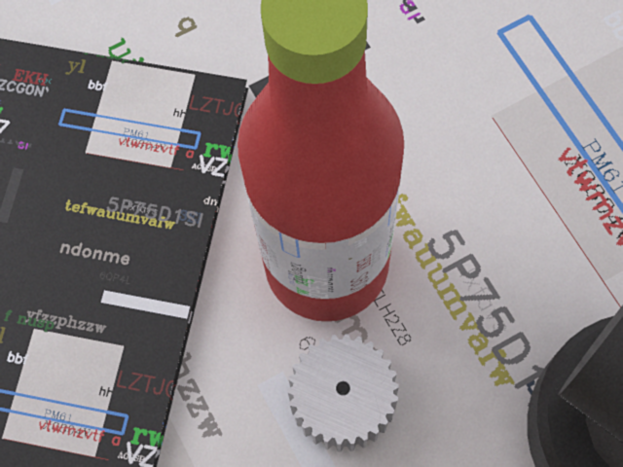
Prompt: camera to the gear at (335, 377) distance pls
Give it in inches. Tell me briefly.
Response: Maybe 18.7 inches.

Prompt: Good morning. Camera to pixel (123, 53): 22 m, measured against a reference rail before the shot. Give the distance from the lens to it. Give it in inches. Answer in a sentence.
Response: 22 m can't be right. It looks like about 22 inches.

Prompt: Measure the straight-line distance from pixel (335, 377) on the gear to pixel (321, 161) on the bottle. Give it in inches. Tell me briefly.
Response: Straight line: 5.9 inches.

